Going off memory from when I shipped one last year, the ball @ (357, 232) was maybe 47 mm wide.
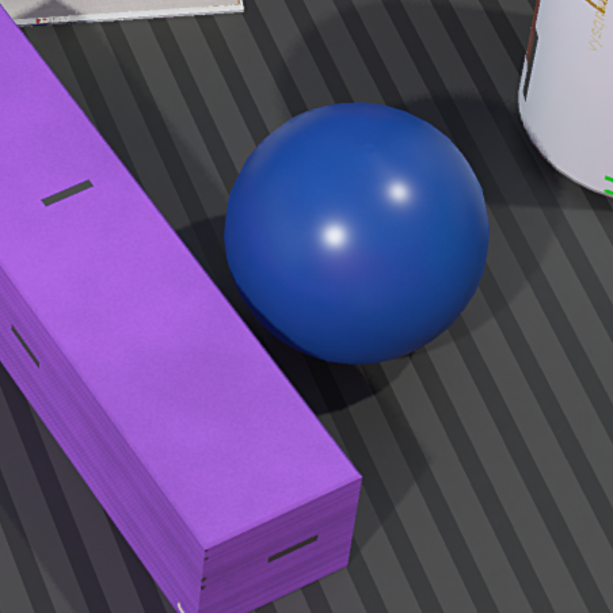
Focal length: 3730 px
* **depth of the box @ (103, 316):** 926 mm
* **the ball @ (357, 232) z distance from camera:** 916 mm
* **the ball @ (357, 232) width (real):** 65 mm
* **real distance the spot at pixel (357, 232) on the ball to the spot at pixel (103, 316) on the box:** 66 mm
